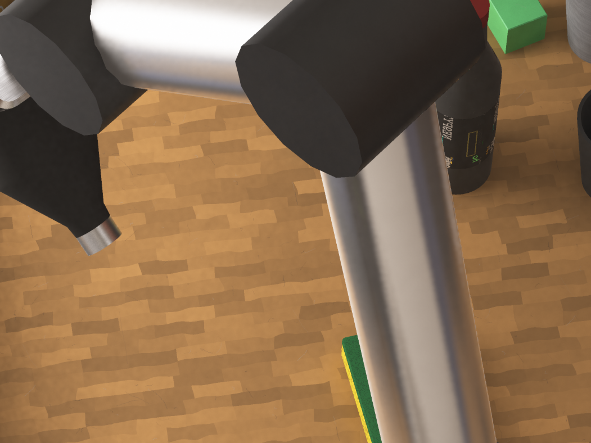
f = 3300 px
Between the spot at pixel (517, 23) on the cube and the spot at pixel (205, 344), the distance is 0.38 m.
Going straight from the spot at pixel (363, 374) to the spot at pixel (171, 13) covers 0.61 m.
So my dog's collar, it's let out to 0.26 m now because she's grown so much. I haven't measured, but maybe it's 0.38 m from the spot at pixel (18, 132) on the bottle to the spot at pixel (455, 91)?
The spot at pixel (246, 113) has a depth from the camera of 2.73 m.
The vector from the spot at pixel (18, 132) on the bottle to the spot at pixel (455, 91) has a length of 0.39 m.
